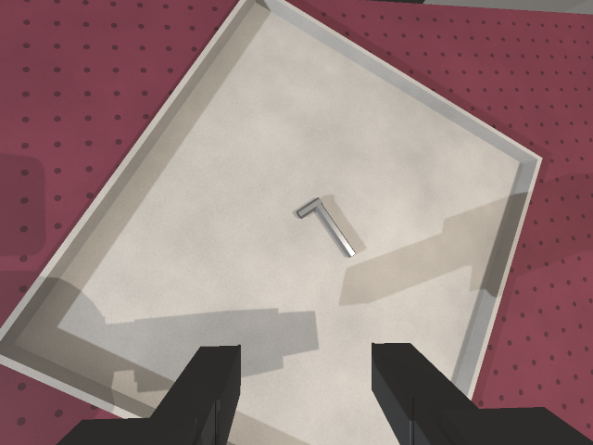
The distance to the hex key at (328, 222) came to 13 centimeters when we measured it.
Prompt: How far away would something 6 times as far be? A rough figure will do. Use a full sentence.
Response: That would be 78 centimeters.

